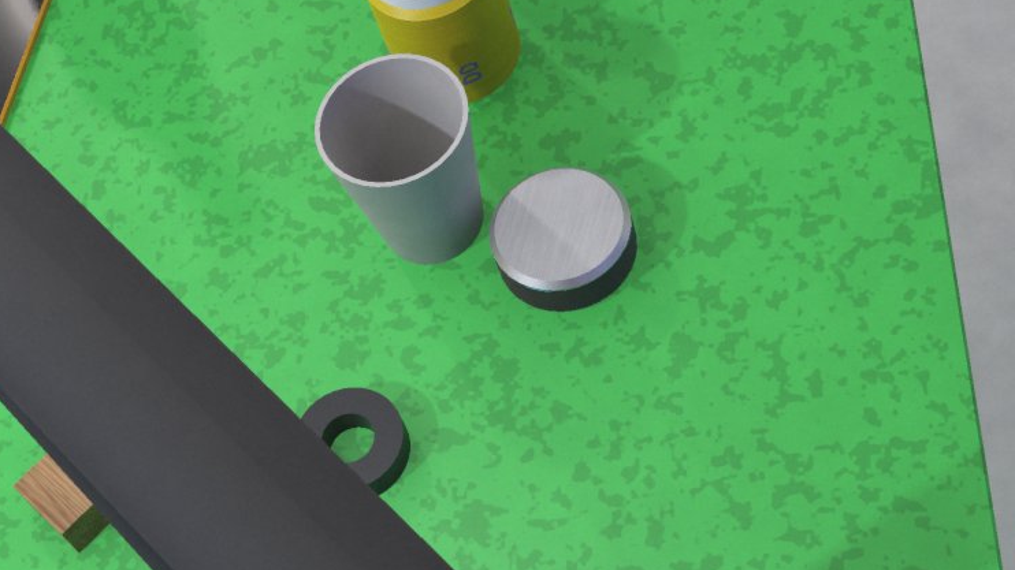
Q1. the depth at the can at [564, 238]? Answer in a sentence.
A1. The depth is 1.25 m.

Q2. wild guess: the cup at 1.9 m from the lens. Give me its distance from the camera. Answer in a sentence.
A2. The depth is 1.3 m.

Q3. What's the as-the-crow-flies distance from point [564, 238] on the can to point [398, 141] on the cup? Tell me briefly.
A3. roughly 0.13 m

